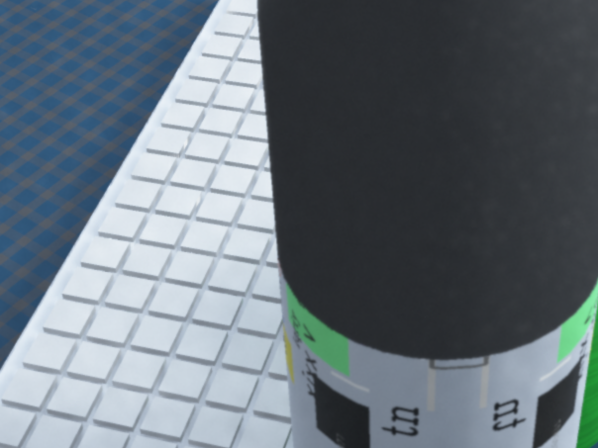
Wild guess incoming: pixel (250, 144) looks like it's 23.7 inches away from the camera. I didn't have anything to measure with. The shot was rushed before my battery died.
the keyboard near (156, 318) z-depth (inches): 21
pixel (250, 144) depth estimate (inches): 24
